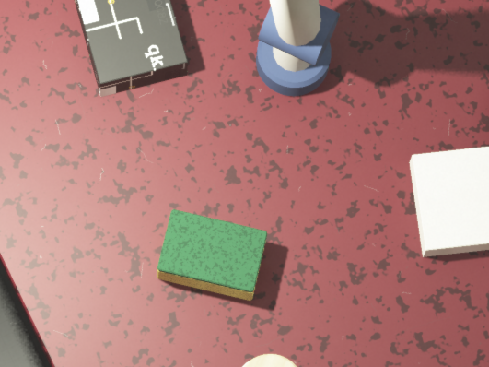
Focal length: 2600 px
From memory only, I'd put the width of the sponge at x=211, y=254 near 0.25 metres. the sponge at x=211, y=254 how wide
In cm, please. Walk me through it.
Depth: about 244.6 cm
Endpoints: (203, 288), (219, 220)
Apparent size = sqrt((219 - 203)^2 + (288 - 220)^2) = 70 px
Physical size = depth * apparent size / focal length = 244.6 * 70 / 2600 = 6.6 cm
